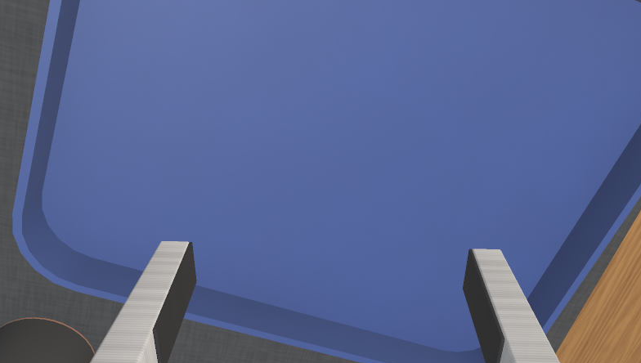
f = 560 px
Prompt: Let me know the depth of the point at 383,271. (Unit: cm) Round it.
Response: 28 centimeters

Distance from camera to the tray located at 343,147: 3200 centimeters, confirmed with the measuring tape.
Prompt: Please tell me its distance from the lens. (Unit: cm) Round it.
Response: I think there's been a mix-up: it looks like 25 centimeters, not 3200 centimeters.

